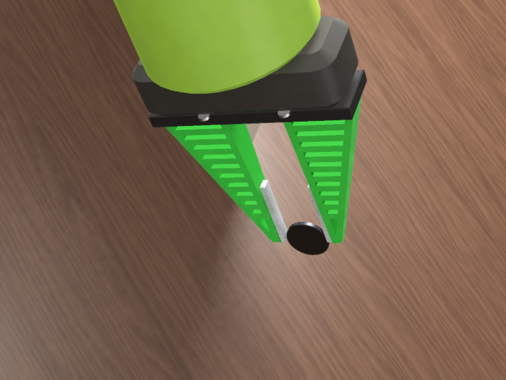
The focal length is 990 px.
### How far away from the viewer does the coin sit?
I'd say 43.5 centimetres.

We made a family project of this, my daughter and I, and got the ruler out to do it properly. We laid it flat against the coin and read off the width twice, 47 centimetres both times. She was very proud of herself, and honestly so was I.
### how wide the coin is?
Roughly 1.9 centimetres. The 47 centimetres figure must have the wrong number or unit.

